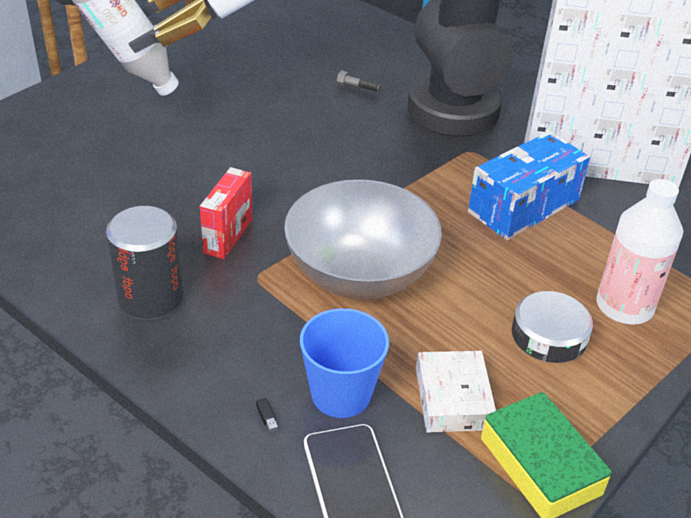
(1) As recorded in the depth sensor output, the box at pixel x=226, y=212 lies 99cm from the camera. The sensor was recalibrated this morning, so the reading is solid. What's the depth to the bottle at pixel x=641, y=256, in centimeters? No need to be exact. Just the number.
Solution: 91
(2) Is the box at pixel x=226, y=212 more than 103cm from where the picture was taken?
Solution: No
